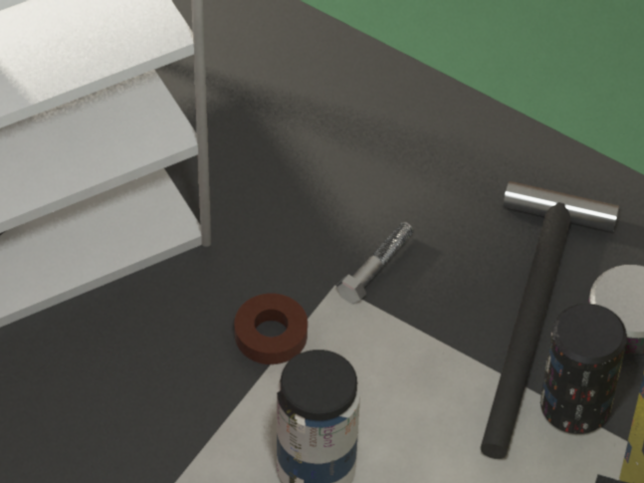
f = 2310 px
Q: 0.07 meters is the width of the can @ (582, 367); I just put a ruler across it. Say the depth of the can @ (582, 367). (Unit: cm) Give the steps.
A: Real size = 7.0 cm, as given
Edges: (546, 360), (618, 376)
Size in the image = sqrt((618 - 546)**2 + (376 - 360)**2) = 74 px
Distance from the camera = focal length * real size / size in the image = 2310 * 7.0 / 74 = 218.5 cm
